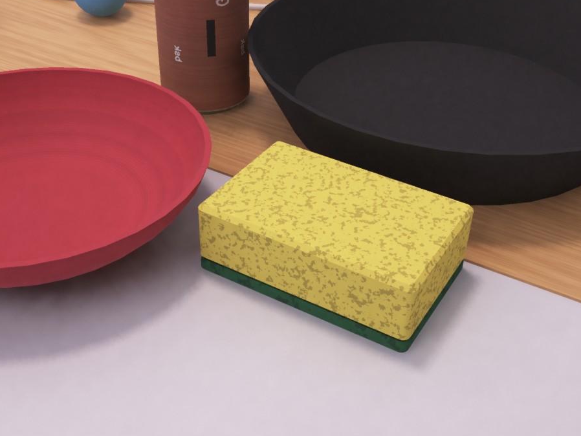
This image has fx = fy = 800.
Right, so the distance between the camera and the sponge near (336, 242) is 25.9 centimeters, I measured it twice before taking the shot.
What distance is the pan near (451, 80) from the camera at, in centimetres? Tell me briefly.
40.6 cm from the camera.
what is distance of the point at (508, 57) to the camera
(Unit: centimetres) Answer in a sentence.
That's 42.9 cm.
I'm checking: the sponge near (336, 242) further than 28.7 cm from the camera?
No
